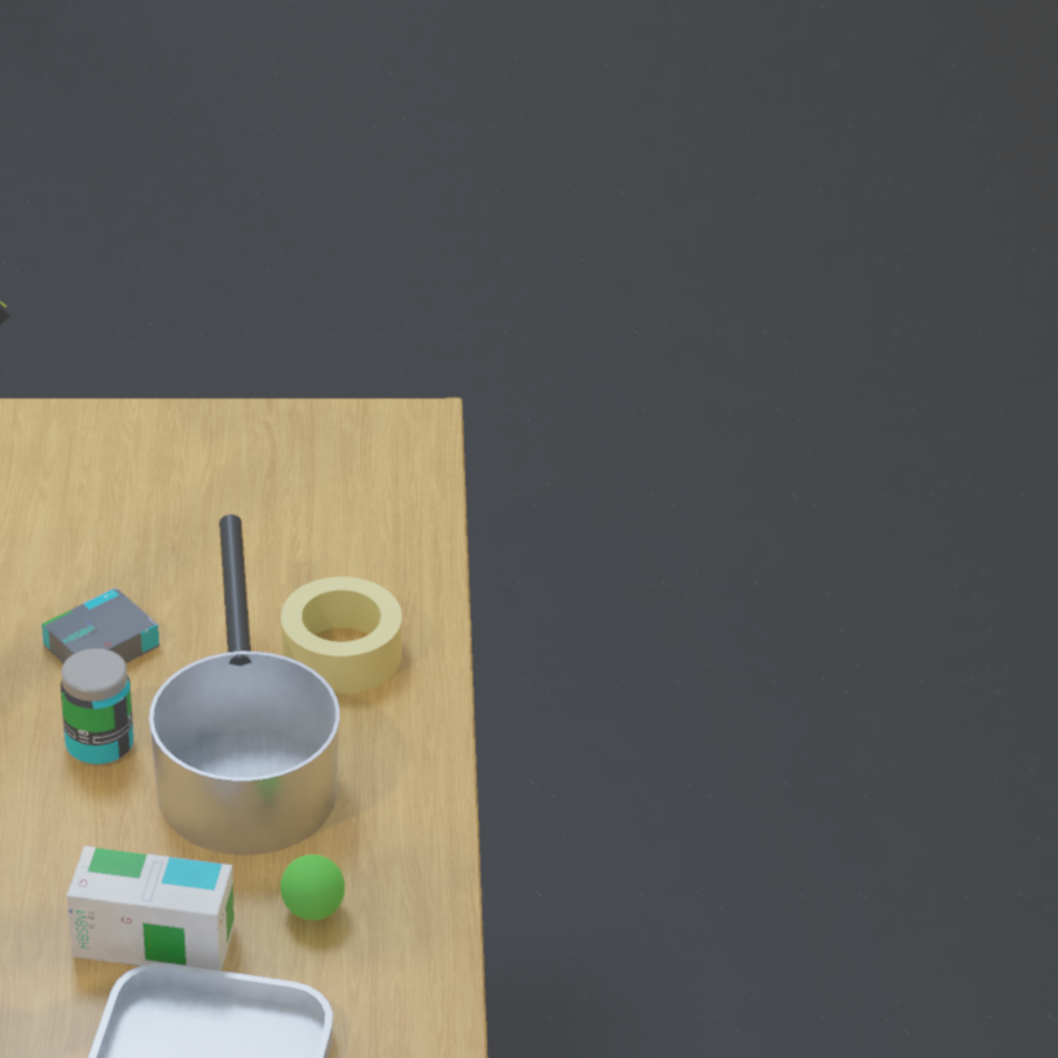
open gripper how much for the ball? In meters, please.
approx. 0.06 m

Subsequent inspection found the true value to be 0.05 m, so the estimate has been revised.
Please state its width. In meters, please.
0.05 m

